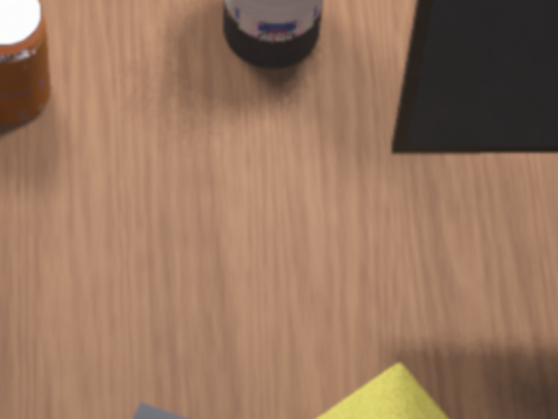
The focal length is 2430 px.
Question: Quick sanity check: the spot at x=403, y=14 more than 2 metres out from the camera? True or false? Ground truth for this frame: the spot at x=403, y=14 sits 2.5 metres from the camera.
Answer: true

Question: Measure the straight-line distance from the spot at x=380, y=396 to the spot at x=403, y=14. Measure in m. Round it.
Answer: 0.5 metres

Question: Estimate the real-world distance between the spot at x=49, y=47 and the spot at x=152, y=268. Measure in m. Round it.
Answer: 0.3 metres

